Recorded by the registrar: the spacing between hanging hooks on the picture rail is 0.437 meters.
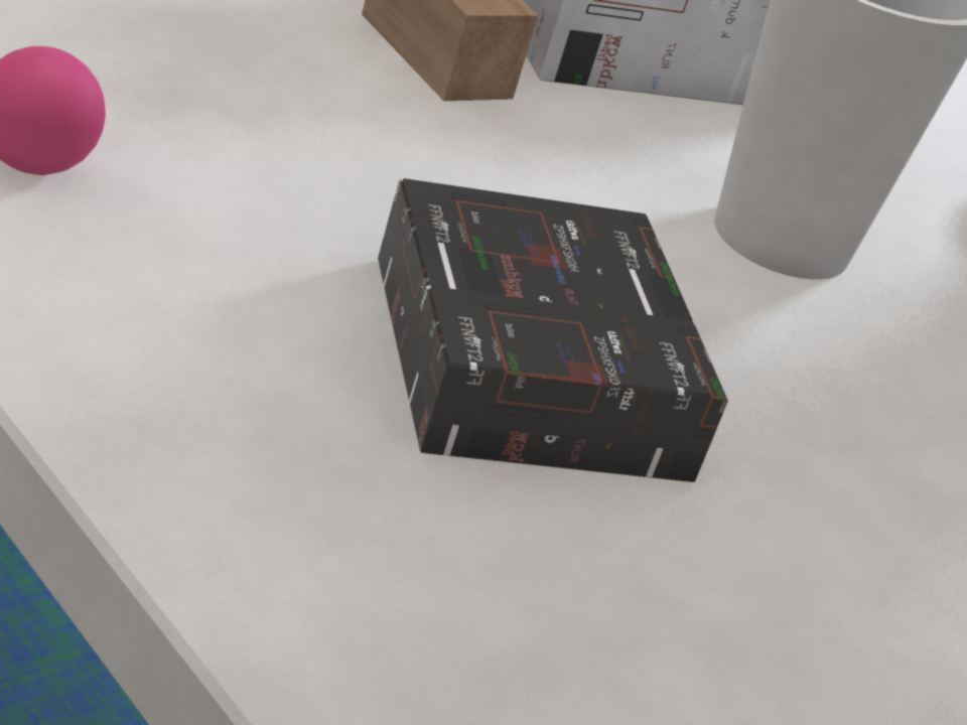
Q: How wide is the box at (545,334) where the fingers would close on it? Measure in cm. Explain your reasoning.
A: Distance ≈ 52.2 cm
Endpoints: (390, 313), (704, 347)
Apparent span = √((704 - 390)² + (347 - 313)²) = 316 px
Focal length ≈ 1930 px
Actual span = distance · apparent span / focal length = 52.2 · 316 / 1930 = 8.5 cm
